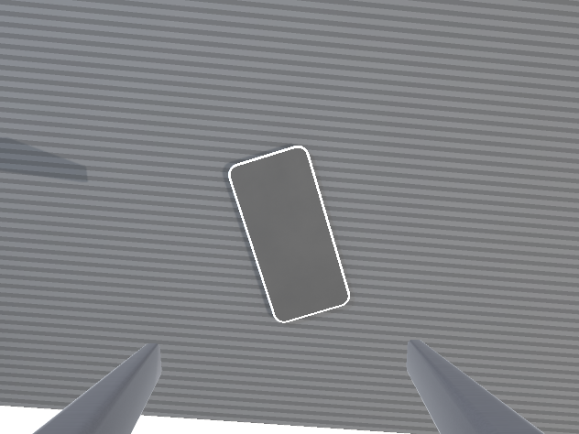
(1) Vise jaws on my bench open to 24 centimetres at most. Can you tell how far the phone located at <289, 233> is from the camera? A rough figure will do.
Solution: 33 centimetres
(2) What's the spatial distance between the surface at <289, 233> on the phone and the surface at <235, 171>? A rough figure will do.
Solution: 7 centimetres
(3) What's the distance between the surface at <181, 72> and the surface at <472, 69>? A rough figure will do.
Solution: 26 centimetres
